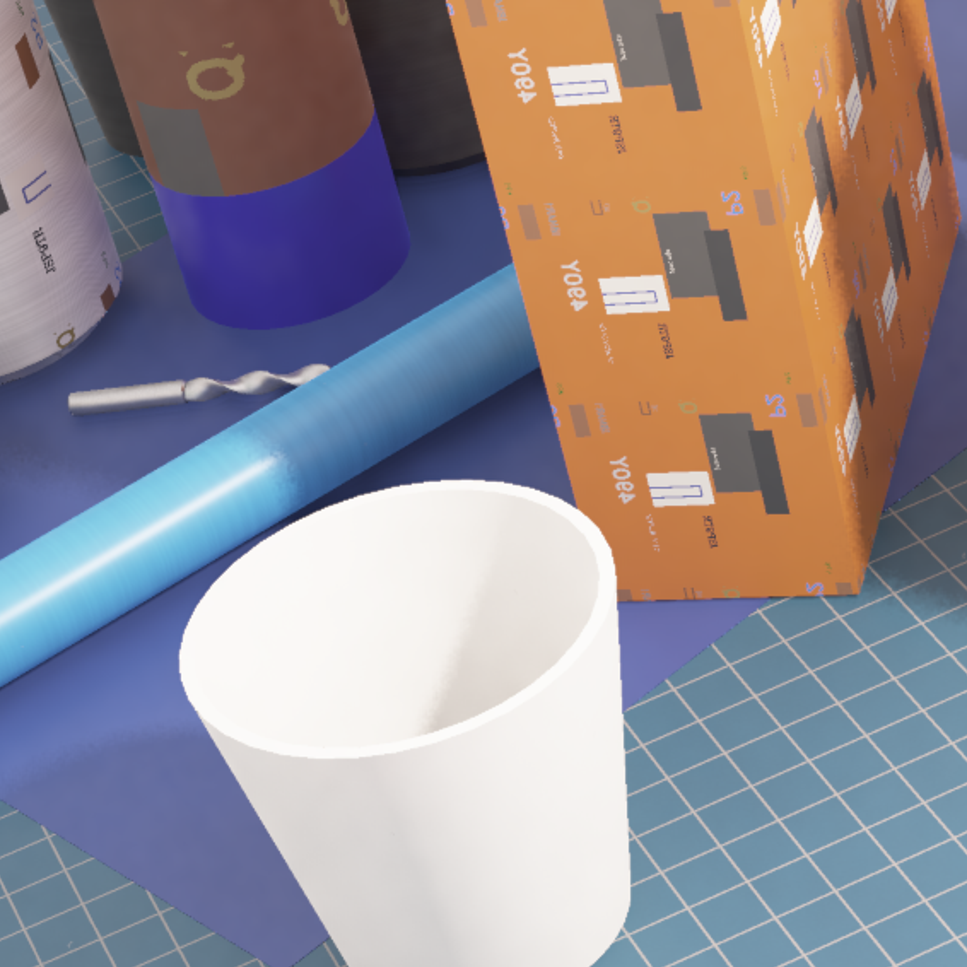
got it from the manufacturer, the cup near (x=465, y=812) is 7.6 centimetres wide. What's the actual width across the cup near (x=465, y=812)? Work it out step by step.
Actual size = 7.6 cm (given)
No estimate is needed, so the answer is 7.6 cm.
